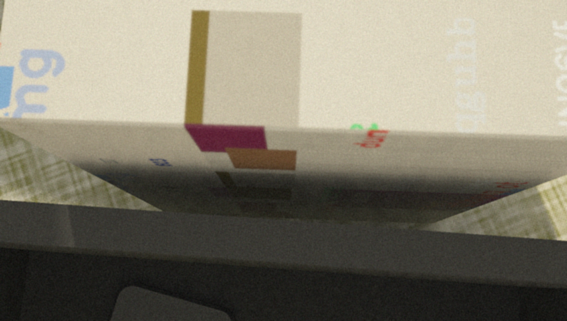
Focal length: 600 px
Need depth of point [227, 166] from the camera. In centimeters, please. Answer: ~18.5 cm.
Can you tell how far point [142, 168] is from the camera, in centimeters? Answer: ~19.3 cm.
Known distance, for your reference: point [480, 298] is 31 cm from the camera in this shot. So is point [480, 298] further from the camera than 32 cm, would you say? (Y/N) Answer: N.
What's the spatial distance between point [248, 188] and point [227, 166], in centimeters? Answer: ~4.2 cm.
